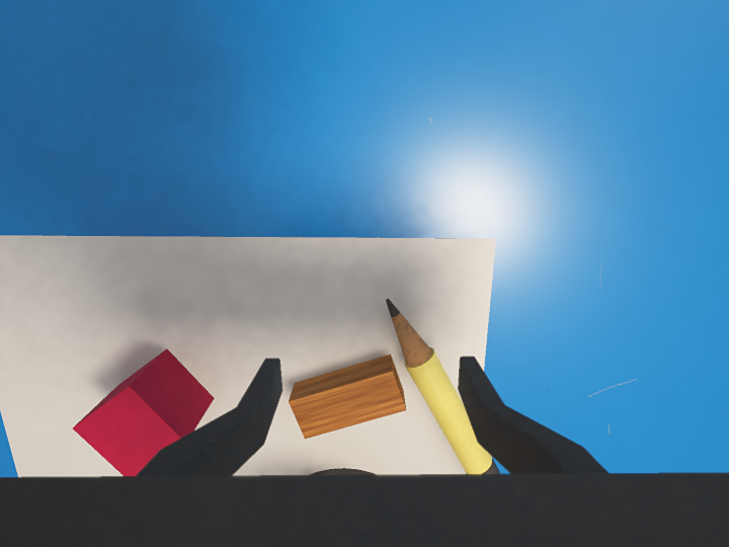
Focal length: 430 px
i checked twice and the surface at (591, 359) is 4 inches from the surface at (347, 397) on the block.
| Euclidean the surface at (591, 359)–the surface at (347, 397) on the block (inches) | 4 |
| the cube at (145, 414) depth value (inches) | 6 |
